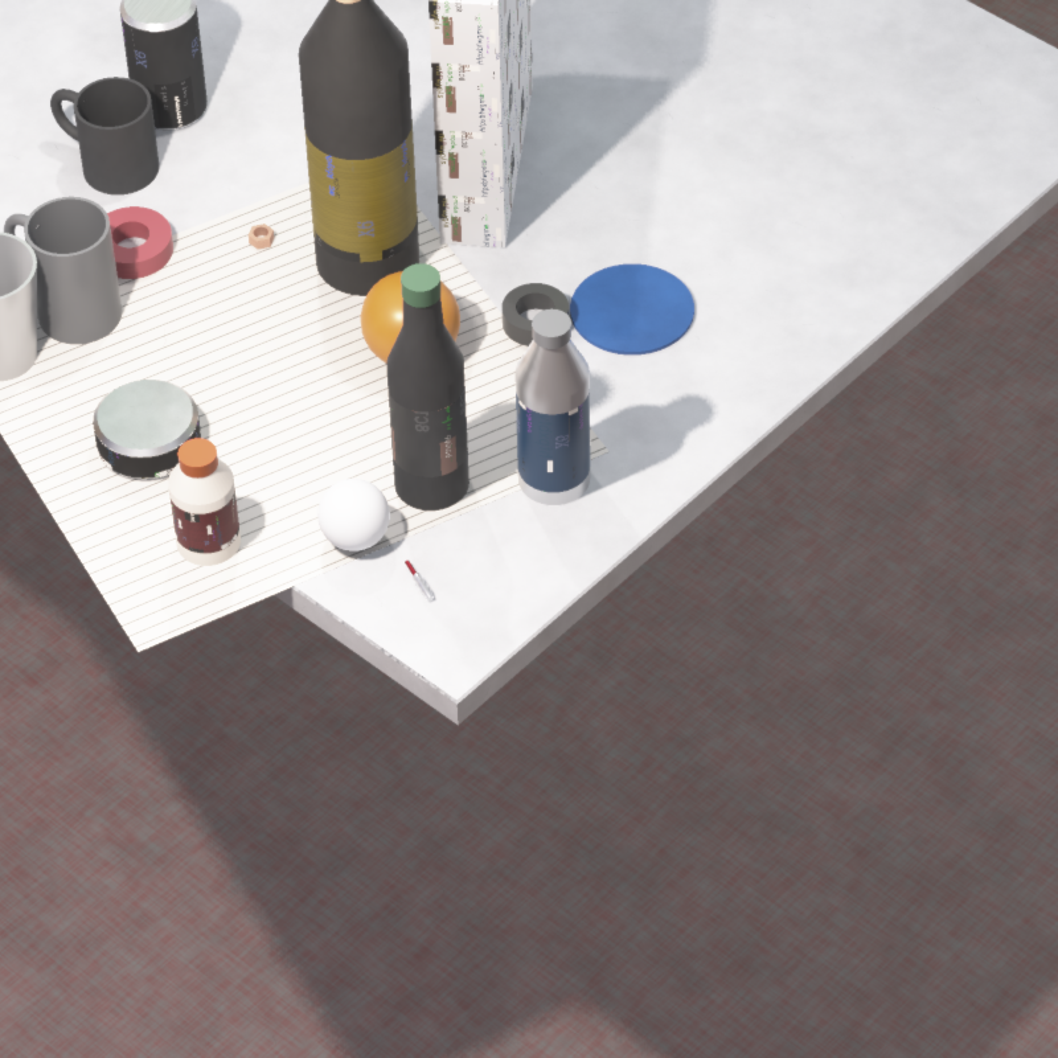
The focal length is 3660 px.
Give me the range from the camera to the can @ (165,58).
10.3 feet or so.
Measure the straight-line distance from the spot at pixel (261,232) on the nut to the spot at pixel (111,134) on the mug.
approx 0.5 feet
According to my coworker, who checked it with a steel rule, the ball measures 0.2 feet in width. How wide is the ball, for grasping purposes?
0.2 feet
